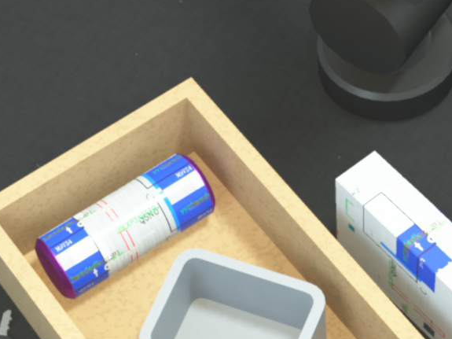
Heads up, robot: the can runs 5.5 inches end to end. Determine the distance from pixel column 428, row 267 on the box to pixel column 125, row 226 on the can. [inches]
9.1 inches.
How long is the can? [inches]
5.5 inches.
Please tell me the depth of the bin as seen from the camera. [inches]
50.4 inches.
